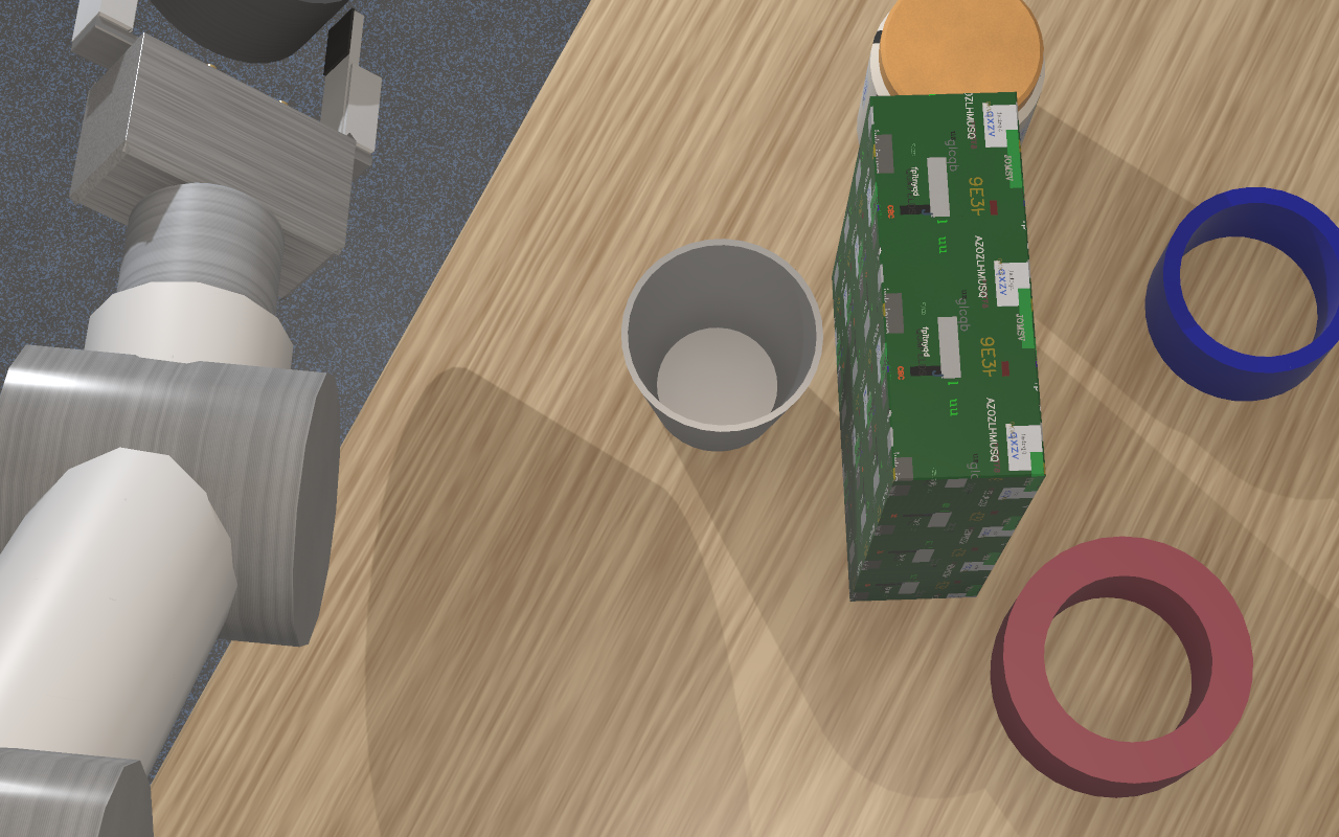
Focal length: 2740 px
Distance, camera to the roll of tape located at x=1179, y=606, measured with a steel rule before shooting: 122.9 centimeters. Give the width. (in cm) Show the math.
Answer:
Depth = 122.9 cm, as given
Edge pixels: (1028, 759), (1212, 574)
Size in the image = sqrt((1212 - 1028)^2 + (759 - 574)^2) = 261 px
True size = depth * size in the image / focal length = 122.9 * 261 / 2740 = 11.7 cm
